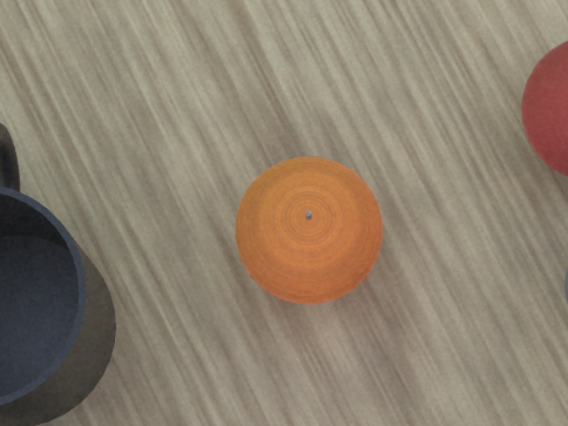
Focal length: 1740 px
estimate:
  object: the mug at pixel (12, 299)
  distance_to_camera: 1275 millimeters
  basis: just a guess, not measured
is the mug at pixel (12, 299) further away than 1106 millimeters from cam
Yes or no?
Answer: No
